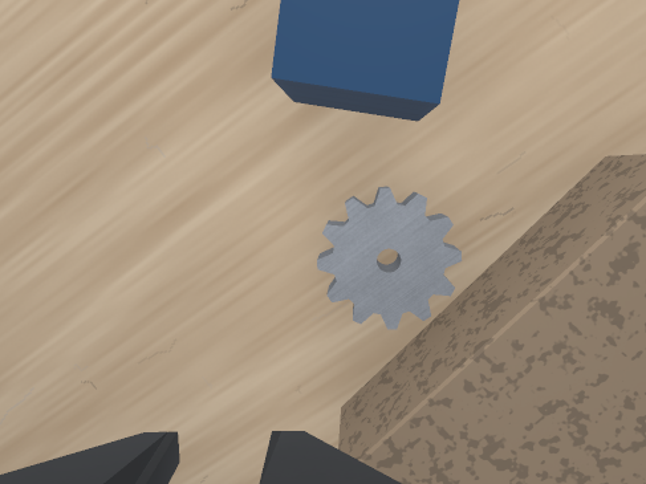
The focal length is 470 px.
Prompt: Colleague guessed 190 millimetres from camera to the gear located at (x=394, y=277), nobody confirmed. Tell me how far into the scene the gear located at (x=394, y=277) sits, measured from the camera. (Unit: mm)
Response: Around 143 millimetres.

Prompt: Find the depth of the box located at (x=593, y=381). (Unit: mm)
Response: Around 114 millimetres.

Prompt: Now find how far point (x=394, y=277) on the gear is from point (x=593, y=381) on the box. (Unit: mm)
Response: Around 59 millimetres.

